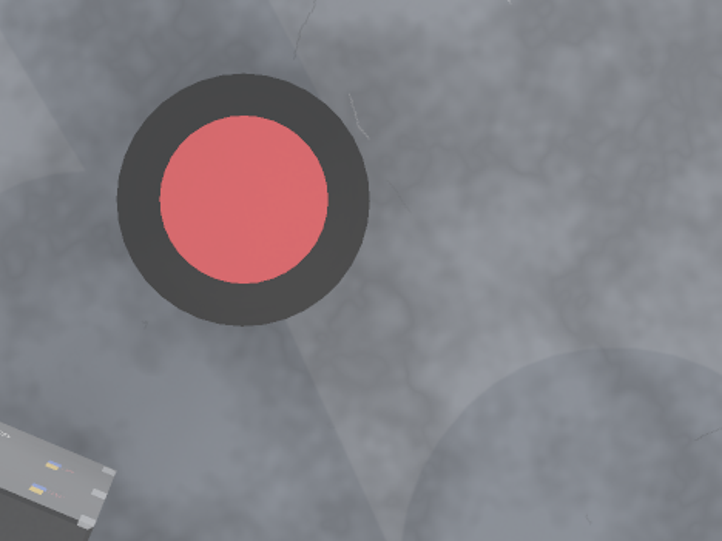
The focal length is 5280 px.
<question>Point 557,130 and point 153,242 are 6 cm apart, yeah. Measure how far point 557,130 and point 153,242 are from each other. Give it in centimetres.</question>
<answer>6</answer>
